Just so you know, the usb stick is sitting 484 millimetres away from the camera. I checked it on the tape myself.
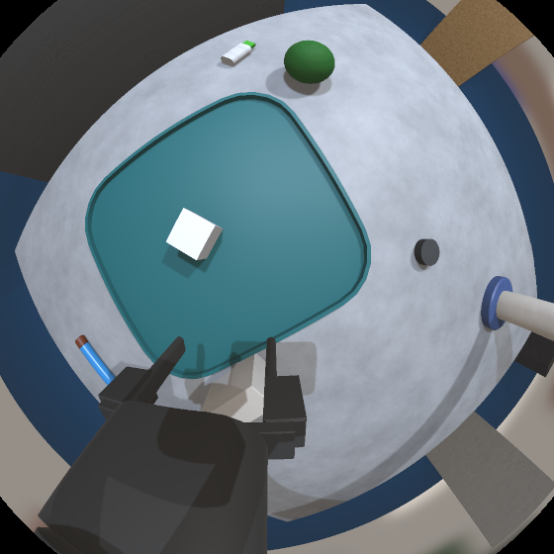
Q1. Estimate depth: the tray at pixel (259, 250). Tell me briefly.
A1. Estimated at 209 millimetres.

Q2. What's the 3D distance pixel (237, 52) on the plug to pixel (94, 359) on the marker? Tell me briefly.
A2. That's roughly 428 millimetres.

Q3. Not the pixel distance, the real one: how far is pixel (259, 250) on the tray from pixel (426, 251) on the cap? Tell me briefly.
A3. I get 185 millimetres.

